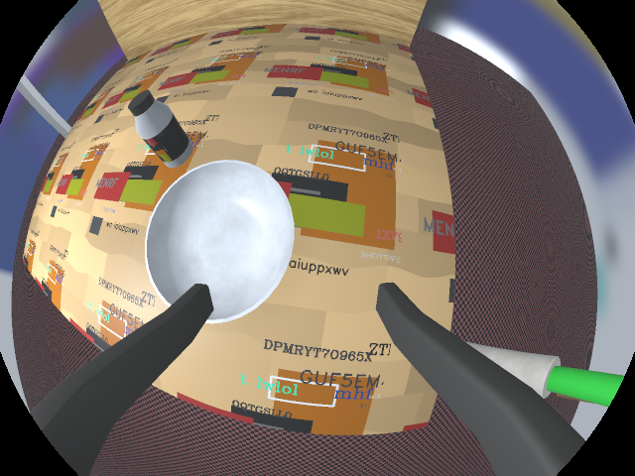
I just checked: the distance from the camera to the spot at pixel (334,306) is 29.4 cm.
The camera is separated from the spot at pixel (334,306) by 29.4 cm.
